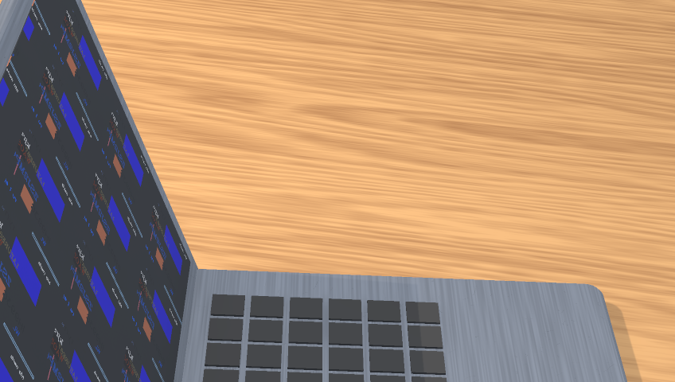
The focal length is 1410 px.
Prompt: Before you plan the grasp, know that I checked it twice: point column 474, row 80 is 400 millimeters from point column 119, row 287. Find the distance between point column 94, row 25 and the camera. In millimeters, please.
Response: 957 millimeters

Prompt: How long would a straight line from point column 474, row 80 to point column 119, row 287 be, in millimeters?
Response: 400 millimeters

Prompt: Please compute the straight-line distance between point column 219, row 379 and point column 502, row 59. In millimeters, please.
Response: 394 millimeters

